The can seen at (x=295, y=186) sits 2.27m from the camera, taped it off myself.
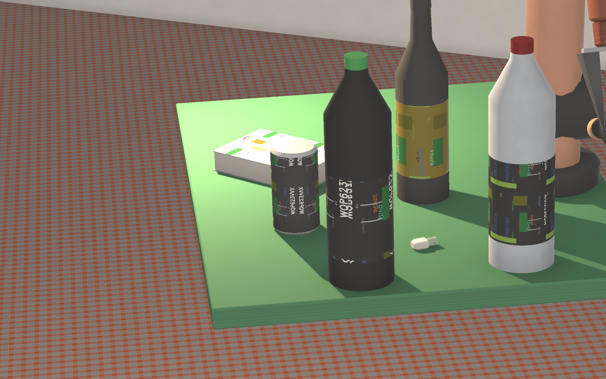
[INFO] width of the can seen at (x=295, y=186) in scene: 0.05m.
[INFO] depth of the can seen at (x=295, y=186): 2.27m.
